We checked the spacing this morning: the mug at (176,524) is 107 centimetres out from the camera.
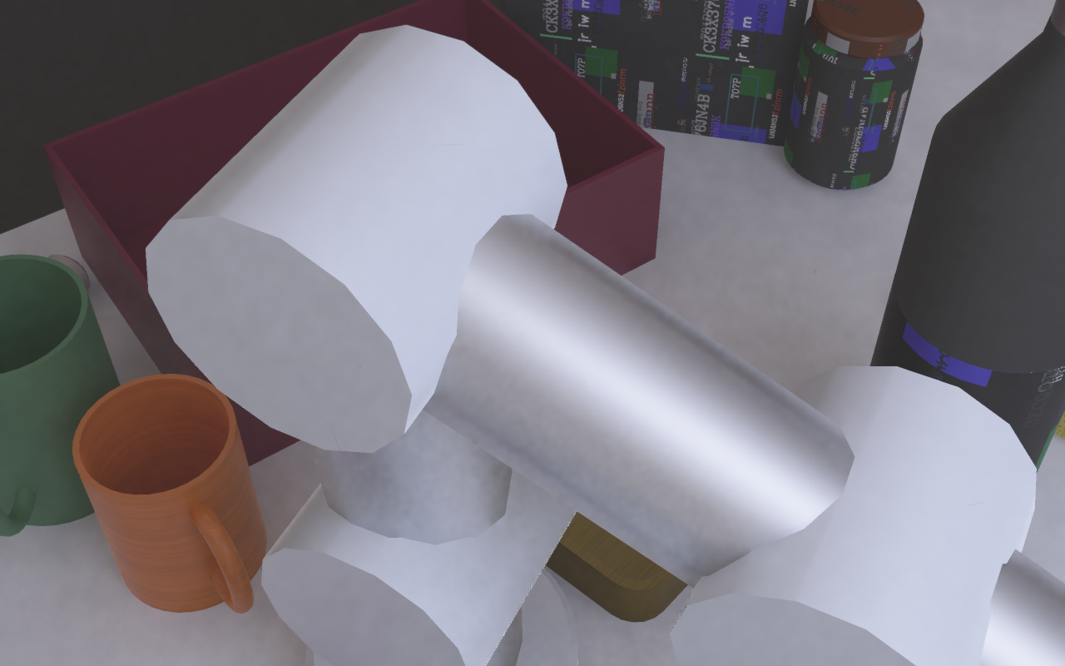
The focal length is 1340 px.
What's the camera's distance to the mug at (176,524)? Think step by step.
Depth = 107.0 cm (from the question)
Answer: 107.0 cm
